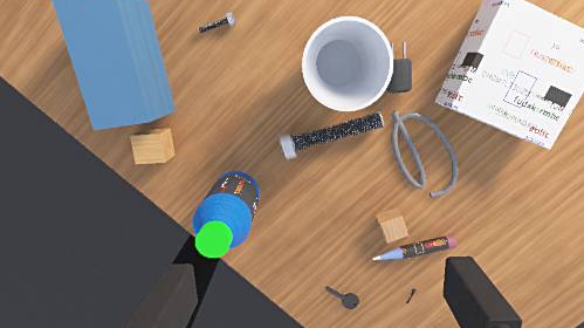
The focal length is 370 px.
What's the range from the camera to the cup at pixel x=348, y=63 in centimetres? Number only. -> 40.1
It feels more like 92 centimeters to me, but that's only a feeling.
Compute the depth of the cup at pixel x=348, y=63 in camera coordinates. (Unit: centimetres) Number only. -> 40.1
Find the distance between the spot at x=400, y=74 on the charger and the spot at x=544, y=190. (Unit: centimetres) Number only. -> 24.2
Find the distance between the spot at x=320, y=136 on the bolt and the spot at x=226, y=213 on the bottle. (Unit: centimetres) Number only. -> 13.3
